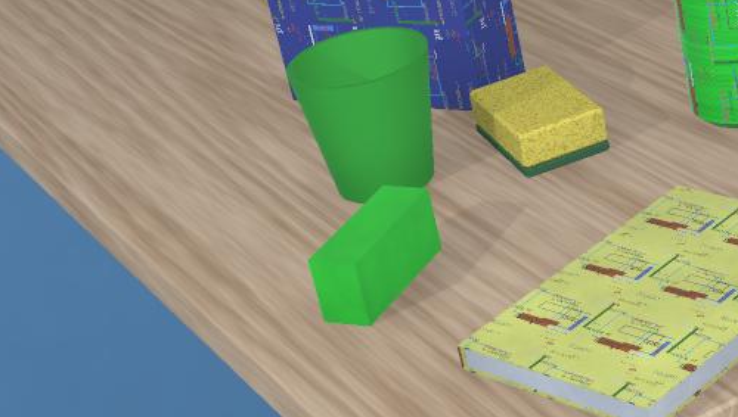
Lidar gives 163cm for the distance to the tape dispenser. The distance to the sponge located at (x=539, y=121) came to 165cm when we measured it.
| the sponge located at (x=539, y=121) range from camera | 165cm |
